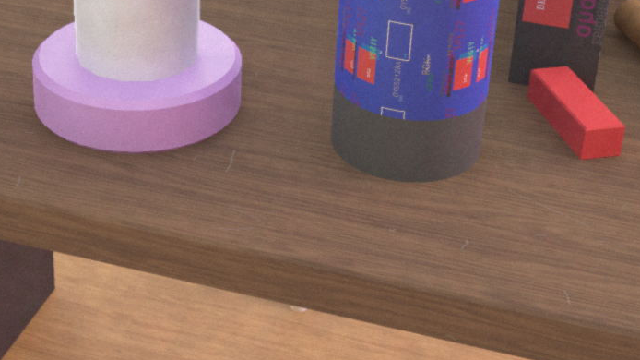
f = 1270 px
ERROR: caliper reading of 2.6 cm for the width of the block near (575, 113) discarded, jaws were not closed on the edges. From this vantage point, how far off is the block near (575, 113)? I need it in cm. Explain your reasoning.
Real size ≈ 3.1 cm
Opposite edges: (556, 129), (595, 95)
Size in the image = √((595 − 556)² + (129 − 95)²) = 52 px
Distance = focal length × real size ÷ size in the image = 1270 × 3.1 ÷ 52 = 75.7 cm
